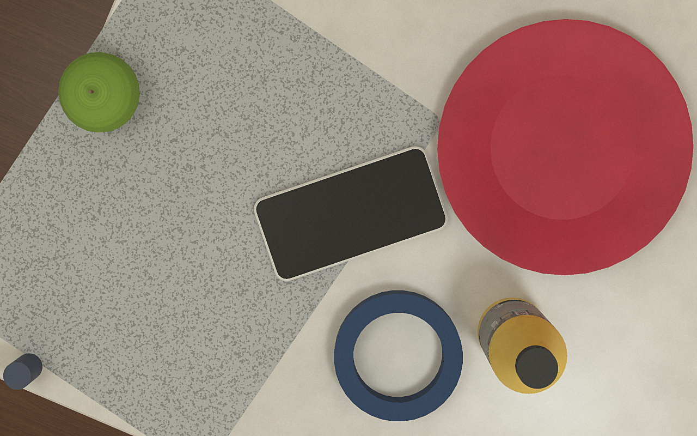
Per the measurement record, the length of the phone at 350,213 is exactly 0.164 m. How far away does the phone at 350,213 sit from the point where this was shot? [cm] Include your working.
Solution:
Real size ≈ 16.4 cm (your figure)
Edge pixels: (265, 242), (436, 184)
Size in pixels = √((436 - 265)² + (242 - 184)²) = 181 px
Focal length ≈ 1420 px
Depth = focal length · real size / size in pixels = 1420 · 16.4 / 181 = 128.7 cm
